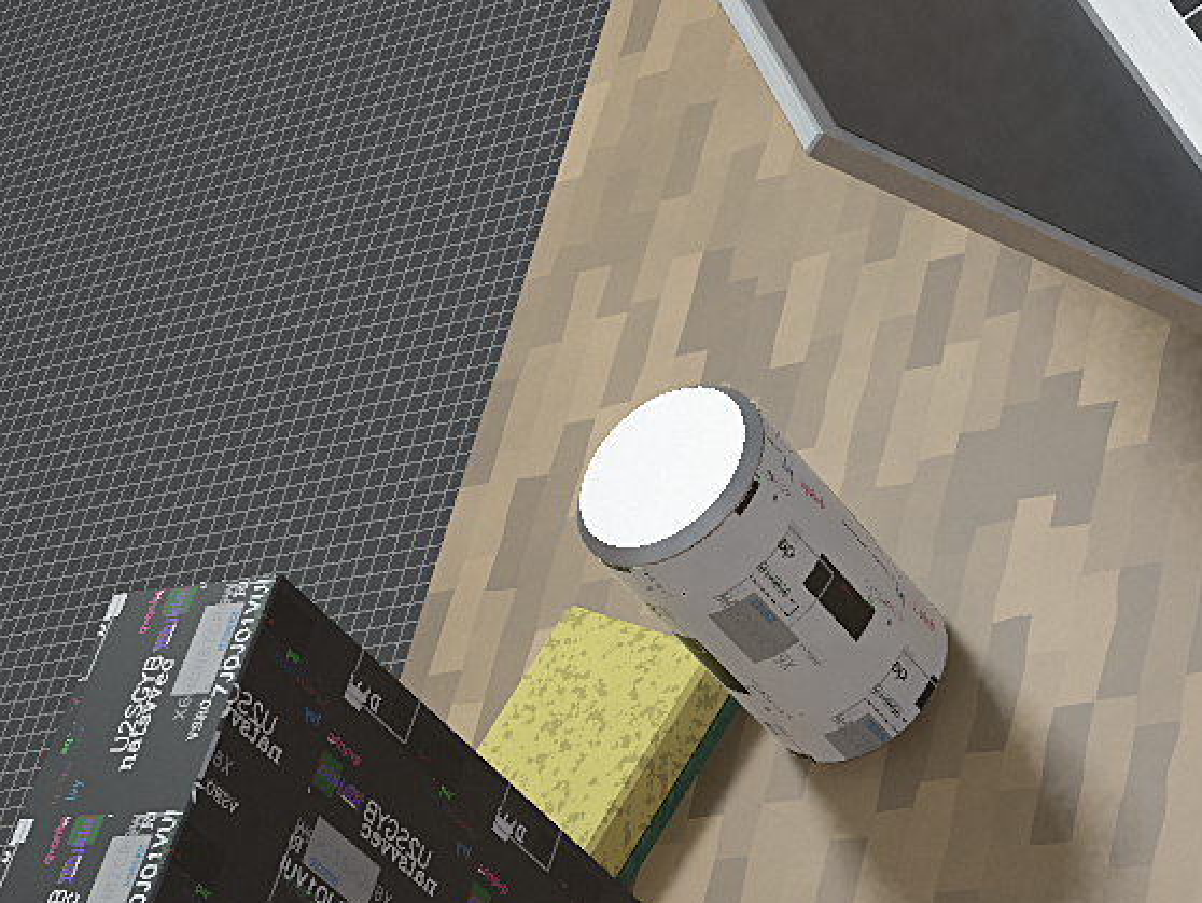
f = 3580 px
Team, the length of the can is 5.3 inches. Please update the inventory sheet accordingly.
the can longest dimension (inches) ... 5.3
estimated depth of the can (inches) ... 42.7
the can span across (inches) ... 2.6
